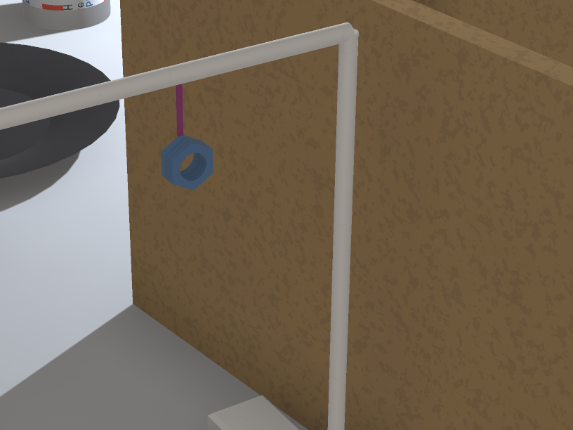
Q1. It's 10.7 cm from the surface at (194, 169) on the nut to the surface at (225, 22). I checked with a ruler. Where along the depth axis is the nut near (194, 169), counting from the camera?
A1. It's 41.4 cm away.

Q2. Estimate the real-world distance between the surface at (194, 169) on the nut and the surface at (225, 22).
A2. The answer is 10.7 cm.

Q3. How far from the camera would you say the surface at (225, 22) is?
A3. The camera is 50.9 cm from the surface at (225, 22).

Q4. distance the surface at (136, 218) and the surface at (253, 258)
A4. Straight line: 6.9 cm.

